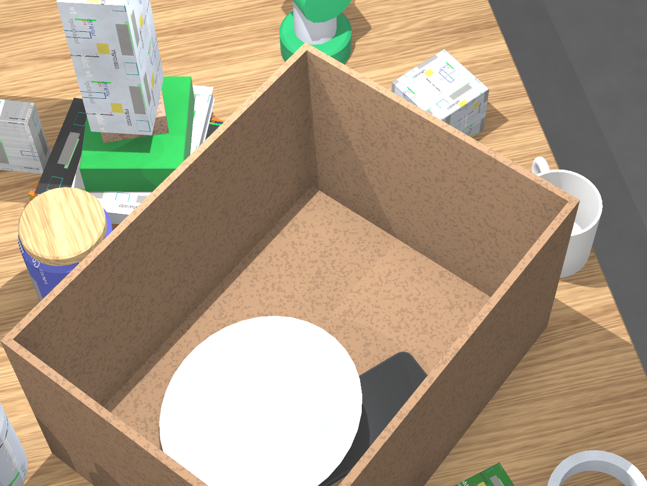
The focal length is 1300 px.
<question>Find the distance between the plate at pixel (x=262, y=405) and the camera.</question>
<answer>1.237 m</answer>
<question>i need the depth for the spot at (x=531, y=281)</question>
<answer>1.128 m</answer>
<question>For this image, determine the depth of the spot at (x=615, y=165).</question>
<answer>2.517 m</answer>
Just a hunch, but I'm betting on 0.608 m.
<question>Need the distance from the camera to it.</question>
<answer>2.517 m</answer>
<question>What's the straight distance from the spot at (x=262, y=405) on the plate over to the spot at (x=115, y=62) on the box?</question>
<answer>0.349 m</answer>
